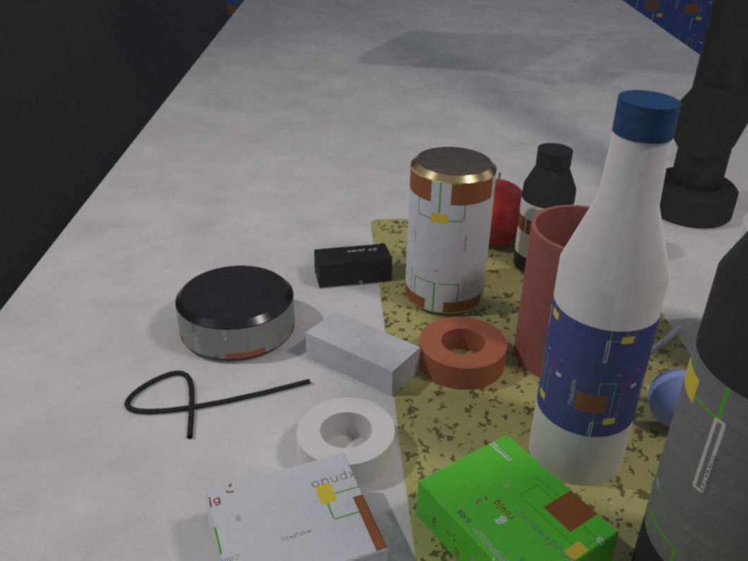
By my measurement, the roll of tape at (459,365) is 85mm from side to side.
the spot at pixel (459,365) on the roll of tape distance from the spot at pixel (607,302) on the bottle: 218mm
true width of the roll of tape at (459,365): 85mm
